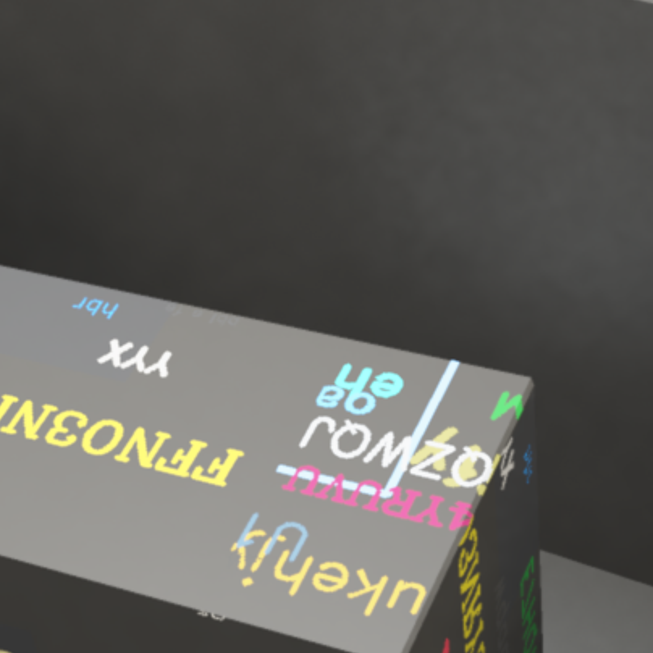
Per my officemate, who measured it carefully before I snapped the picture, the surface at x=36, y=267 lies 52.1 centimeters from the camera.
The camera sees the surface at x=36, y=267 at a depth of 52.1 centimeters.
